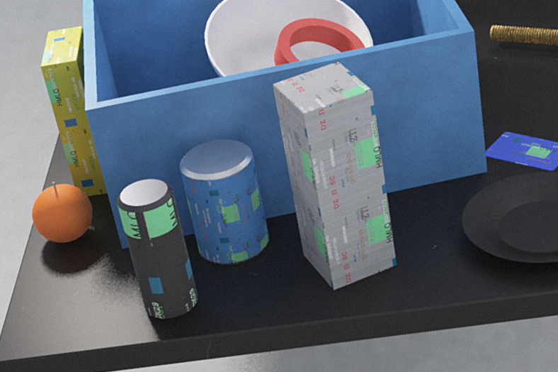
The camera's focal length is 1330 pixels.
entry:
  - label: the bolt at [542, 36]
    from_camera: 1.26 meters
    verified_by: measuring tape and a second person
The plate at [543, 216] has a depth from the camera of 1.03 meters.
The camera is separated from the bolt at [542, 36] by 1.26 meters.
